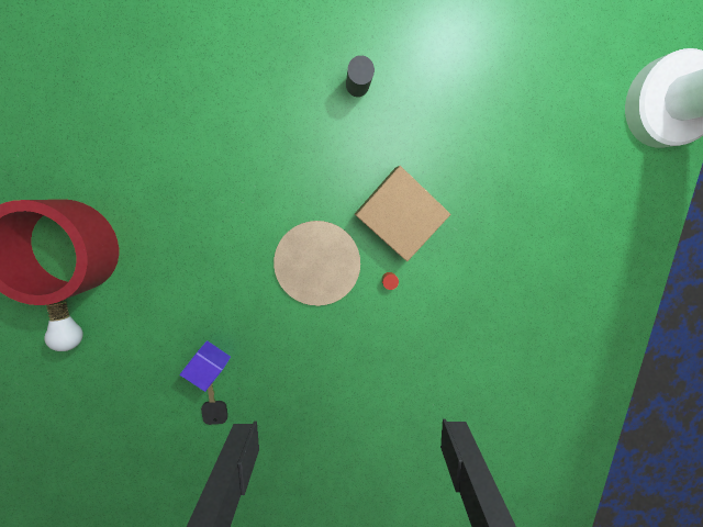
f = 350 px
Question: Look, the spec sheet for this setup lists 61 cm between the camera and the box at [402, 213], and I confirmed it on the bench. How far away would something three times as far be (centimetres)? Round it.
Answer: That comes to 183 cm.

